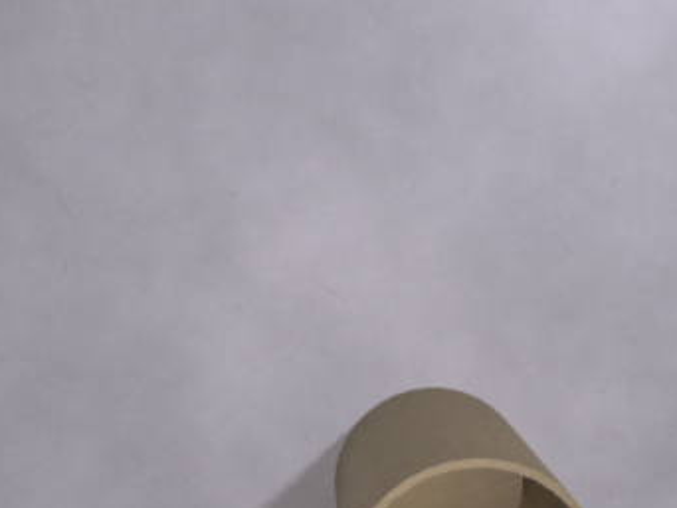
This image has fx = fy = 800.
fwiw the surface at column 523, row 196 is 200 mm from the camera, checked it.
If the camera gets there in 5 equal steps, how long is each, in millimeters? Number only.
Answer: 40
